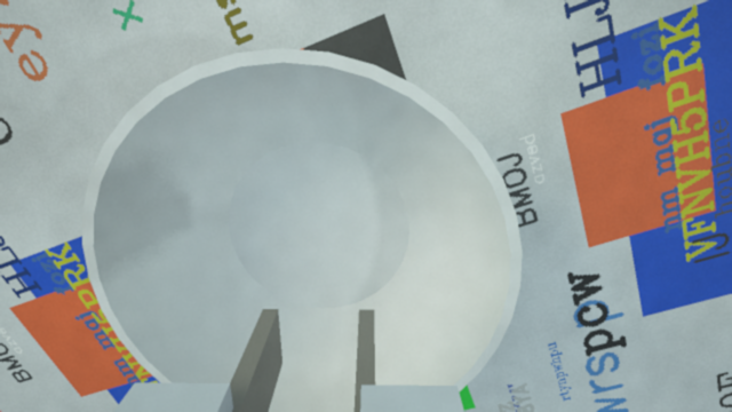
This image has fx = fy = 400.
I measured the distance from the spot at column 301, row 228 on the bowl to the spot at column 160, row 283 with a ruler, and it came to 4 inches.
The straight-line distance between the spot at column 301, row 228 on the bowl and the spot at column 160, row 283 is 4 inches.
